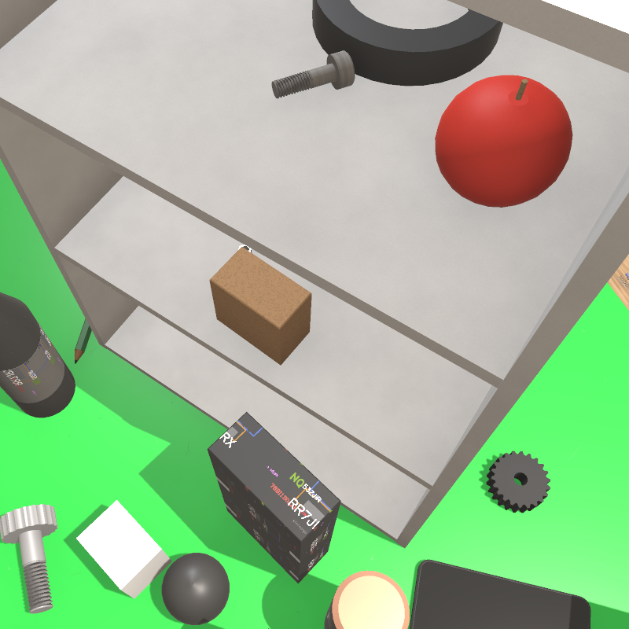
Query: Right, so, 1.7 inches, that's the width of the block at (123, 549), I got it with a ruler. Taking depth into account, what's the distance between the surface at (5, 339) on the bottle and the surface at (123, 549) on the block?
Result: 7.6 inches
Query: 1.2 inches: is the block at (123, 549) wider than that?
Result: yes
